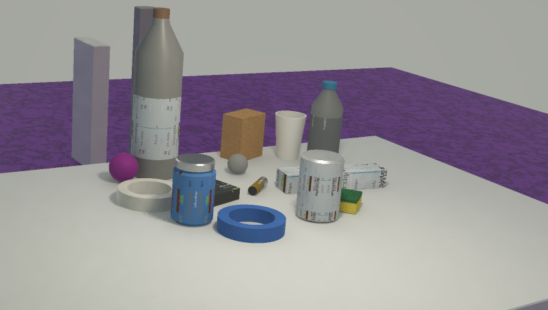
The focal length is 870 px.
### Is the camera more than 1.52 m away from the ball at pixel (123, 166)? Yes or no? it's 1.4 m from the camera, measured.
No.

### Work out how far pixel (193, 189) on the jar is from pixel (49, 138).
I get 3.2 m.

